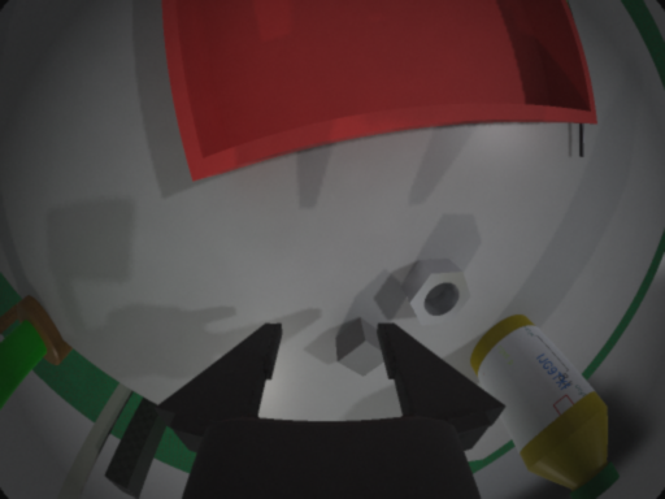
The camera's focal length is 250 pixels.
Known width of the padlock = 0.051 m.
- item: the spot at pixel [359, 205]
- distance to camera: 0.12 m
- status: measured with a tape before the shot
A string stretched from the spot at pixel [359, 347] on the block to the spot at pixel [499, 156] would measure 0.129 m.
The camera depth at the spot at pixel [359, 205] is 0.12 m.
